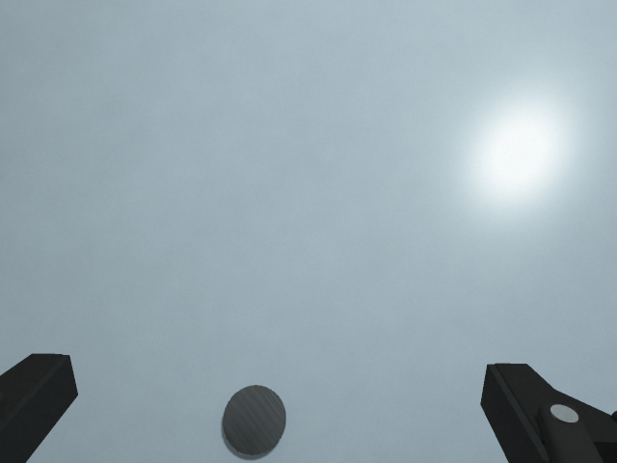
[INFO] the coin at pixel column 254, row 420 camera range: 163 mm
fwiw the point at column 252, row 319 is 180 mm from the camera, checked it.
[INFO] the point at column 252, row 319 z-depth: 180 mm
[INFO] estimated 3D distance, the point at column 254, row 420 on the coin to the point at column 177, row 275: 73 mm
